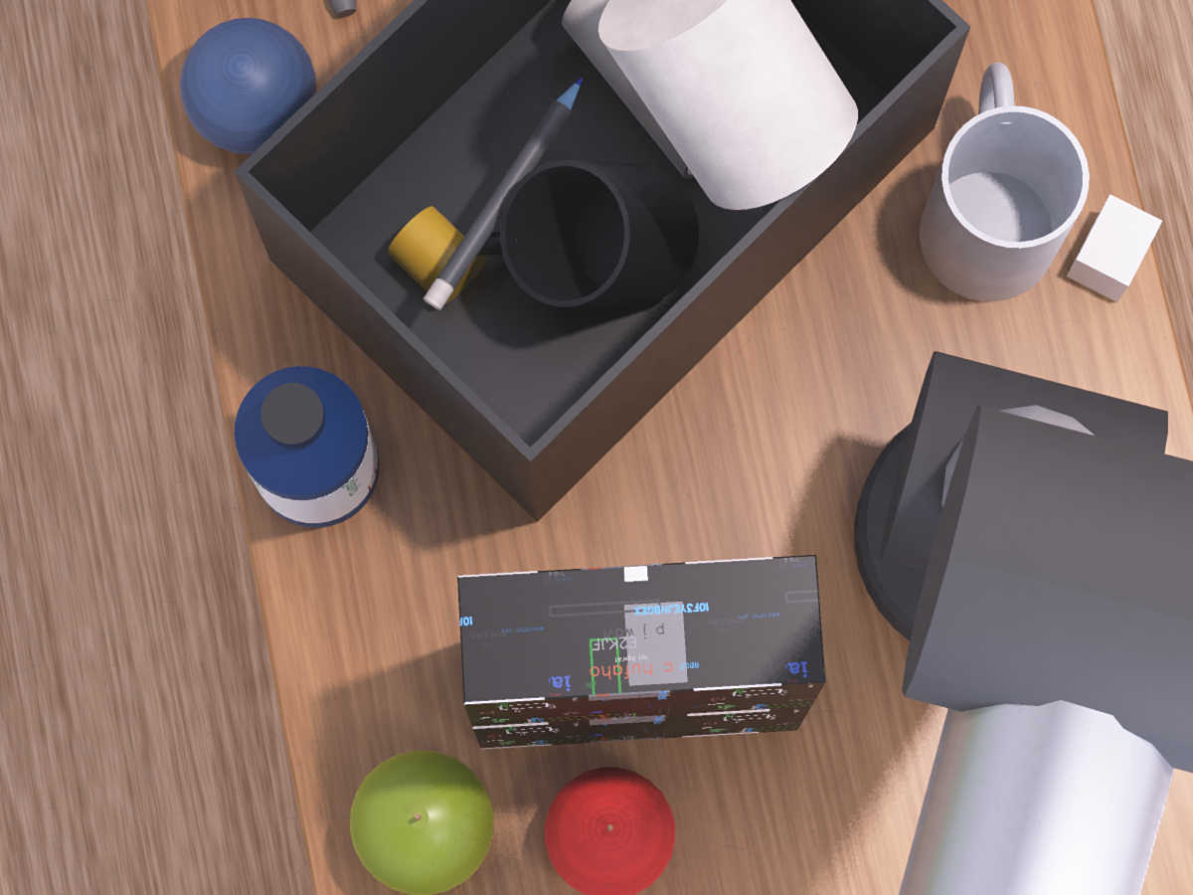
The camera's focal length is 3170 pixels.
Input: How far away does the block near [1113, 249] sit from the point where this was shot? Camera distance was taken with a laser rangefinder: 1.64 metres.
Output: 1.64 metres
